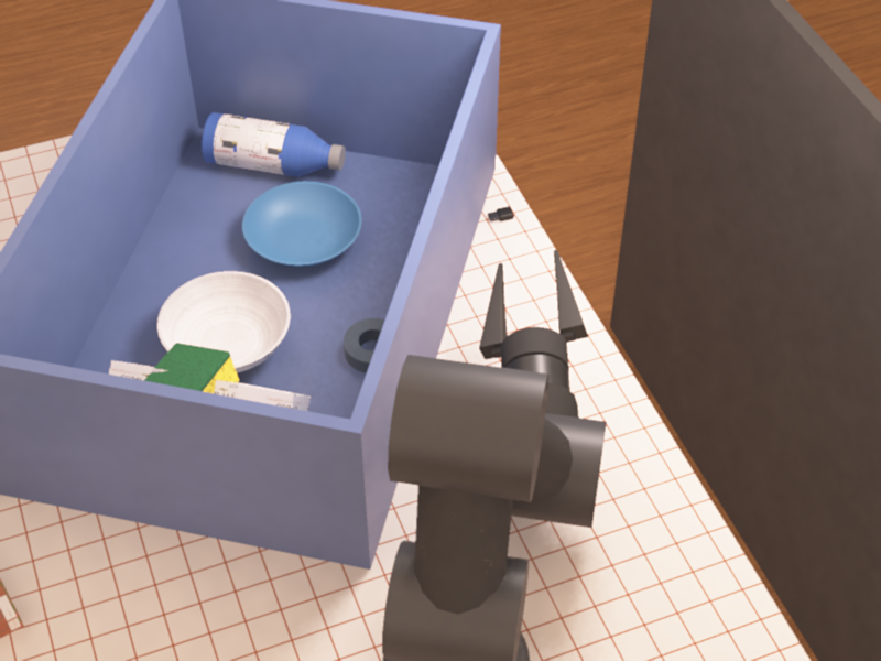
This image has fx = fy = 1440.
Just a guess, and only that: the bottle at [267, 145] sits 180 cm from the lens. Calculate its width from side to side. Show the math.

Distance from the camera ≈ 175.9 cm
Edge pixels: (269, 172), (277, 123)
Span in the image = √((277 - 269)² + (172 - 123)²) = 50 px
Physical span = distance from the camera × span in the image / focal length = 175.9 × 50 / 1440 = 6.1 cm
